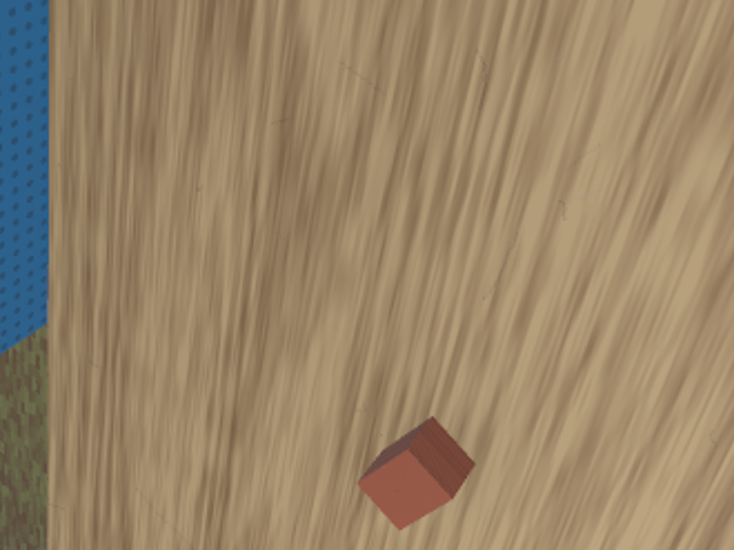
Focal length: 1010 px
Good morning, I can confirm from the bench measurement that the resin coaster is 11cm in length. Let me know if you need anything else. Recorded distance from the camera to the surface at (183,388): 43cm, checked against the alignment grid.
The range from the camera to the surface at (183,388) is 43cm.
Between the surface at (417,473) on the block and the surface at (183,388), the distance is 12cm.
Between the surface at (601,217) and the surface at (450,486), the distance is 11cm.
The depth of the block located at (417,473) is 36cm.
